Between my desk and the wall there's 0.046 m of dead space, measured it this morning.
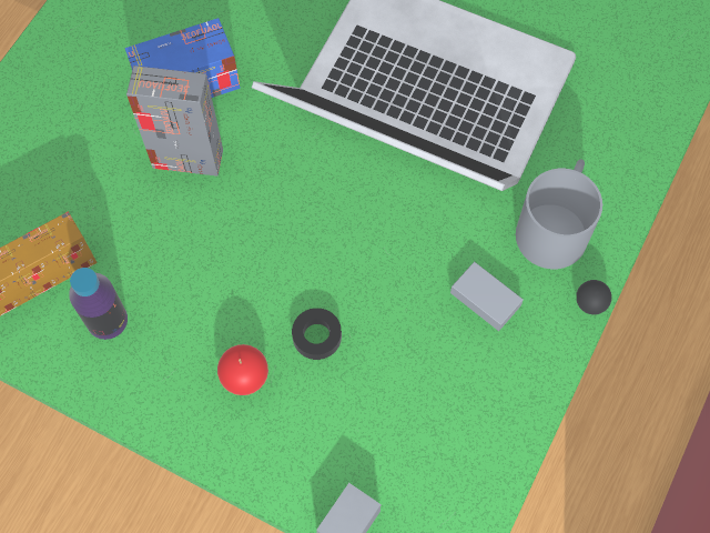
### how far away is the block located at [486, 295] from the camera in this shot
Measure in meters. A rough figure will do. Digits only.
1.4

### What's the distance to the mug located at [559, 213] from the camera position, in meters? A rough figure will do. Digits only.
1.4

